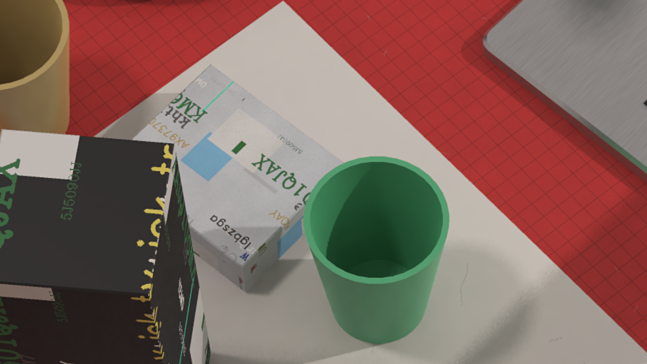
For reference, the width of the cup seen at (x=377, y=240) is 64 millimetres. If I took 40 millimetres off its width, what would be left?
24 millimetres.
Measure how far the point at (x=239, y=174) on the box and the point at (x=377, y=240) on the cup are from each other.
Approximately 76 millimetres.
